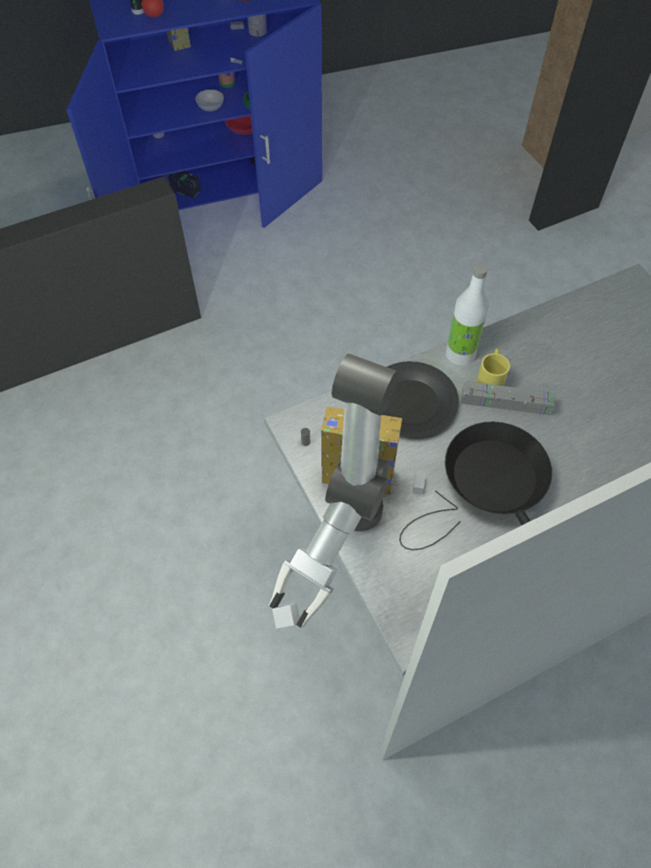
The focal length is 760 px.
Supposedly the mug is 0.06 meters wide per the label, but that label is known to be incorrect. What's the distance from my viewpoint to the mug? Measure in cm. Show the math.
True size ~ 6.5 cm
Edges: (482, 364), (508, 371)
Apparent size = sqrt((508 - 482)**2 + (371 - 364)**2) = 27 px
Depth = focal length * true size / apparent size = 760 * 6.5 / 27 = 183.0 cm
